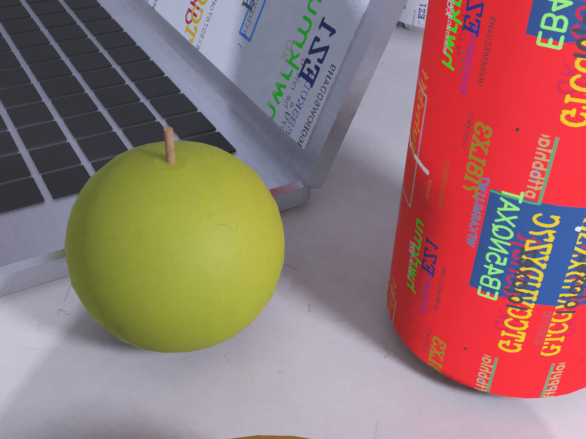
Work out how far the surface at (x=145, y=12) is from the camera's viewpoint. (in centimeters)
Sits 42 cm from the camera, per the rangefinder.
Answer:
The stated value is 42 centimetres.
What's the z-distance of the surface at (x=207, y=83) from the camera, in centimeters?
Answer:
The camera is 36.2 centimetres from the surface at (x=207, y=83).
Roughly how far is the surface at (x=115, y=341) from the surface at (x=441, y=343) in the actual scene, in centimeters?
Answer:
Straight line: 10.2 centimetres.
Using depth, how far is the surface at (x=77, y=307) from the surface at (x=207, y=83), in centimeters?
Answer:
14.6 centimetres
